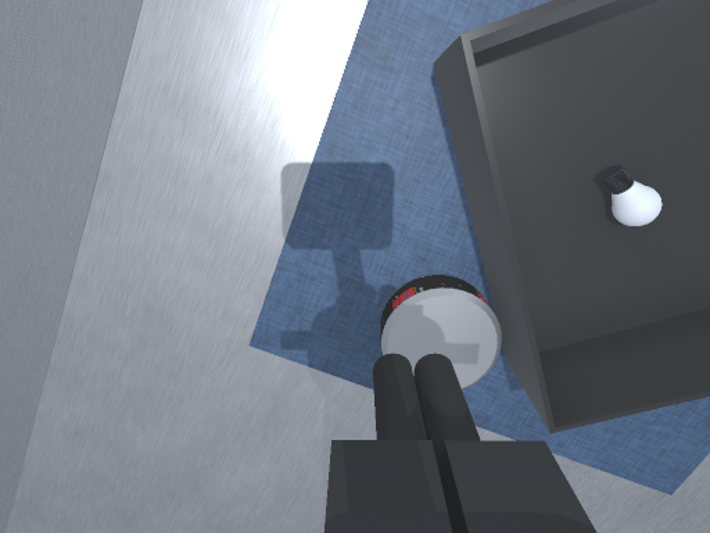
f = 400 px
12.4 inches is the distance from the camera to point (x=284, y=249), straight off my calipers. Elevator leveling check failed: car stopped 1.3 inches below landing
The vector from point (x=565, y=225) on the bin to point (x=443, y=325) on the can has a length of 4.7 inches.
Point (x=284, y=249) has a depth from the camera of 12.4 inches.
